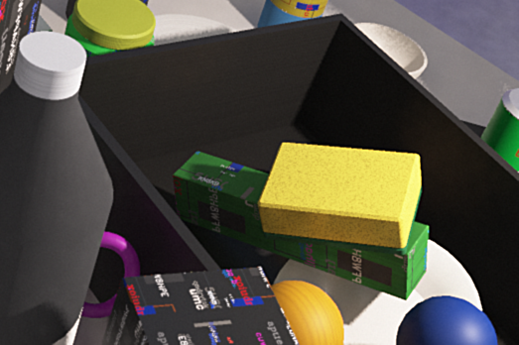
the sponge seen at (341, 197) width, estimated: 72 mm.
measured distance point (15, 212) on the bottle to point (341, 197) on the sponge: 316 mm.
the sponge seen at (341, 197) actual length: 107 mm.
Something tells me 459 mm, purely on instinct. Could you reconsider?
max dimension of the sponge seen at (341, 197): 107 mm.
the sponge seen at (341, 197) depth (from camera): 768 mm.
